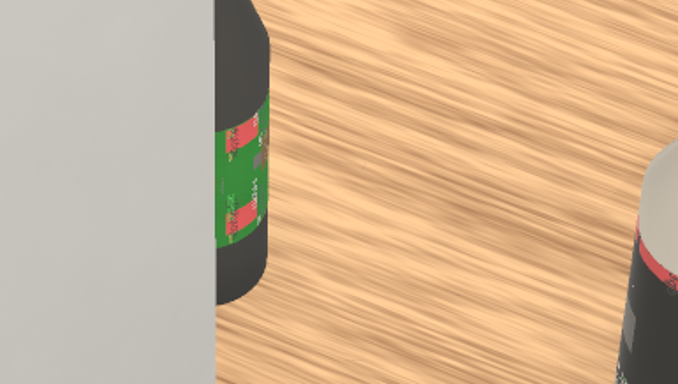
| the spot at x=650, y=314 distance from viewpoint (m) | 1.42 |
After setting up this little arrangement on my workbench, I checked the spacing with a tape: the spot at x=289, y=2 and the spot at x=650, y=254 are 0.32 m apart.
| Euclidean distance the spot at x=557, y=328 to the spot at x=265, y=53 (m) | 0.2 |
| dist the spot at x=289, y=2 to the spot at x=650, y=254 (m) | 0.32 |
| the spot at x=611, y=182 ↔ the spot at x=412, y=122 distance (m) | 0.1 |
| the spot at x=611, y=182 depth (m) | 1.58 |
